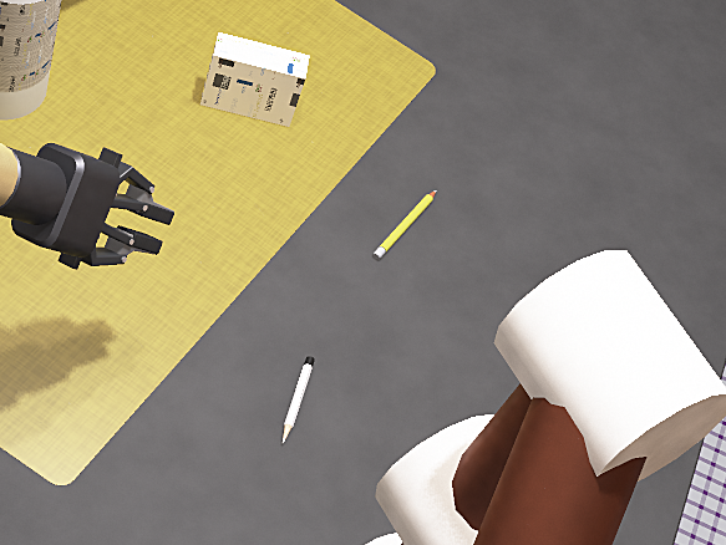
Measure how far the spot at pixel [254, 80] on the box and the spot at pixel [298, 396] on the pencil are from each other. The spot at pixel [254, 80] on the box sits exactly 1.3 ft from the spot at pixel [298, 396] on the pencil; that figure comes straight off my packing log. 1.3 ft
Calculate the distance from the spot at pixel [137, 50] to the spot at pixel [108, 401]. 1.6 ft
